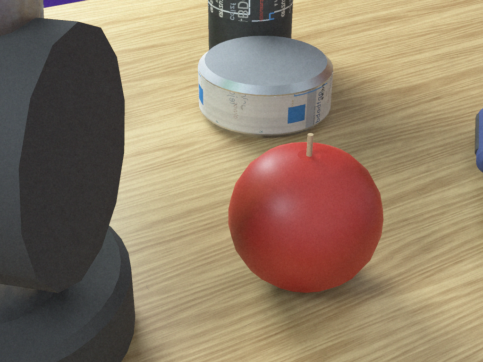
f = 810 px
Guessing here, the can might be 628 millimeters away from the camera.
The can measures 82 millimeters across.
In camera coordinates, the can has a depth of 479 millimeters.
